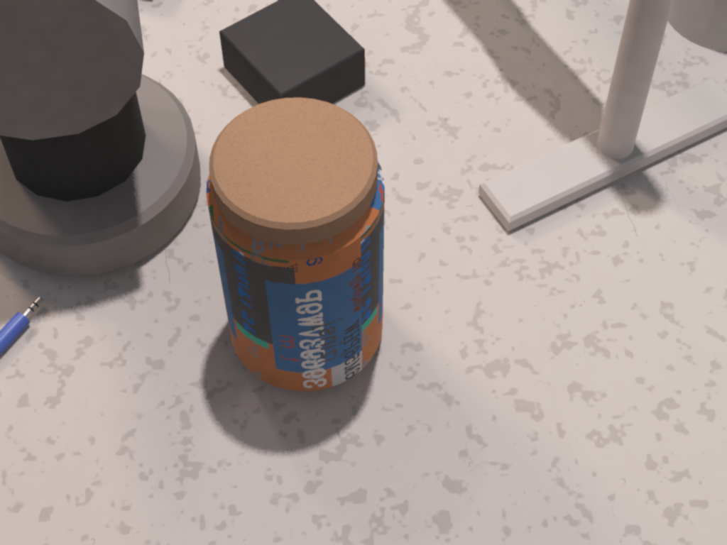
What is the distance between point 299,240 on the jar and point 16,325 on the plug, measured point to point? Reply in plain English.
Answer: My estimate is 19.8cm.
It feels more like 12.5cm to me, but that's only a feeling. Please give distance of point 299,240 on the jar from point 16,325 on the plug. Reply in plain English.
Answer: Straight line: 19.8cm.
